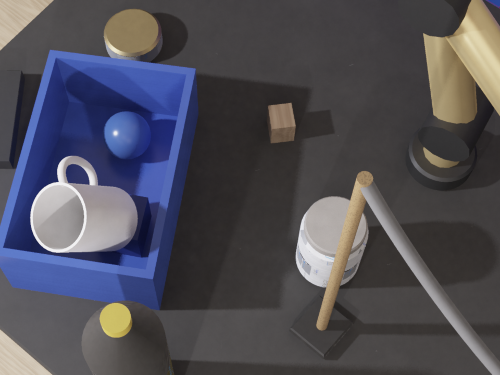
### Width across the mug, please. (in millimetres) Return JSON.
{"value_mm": 128}

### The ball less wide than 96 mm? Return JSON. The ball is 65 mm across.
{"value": true}

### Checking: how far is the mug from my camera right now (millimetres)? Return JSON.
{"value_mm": 1185}

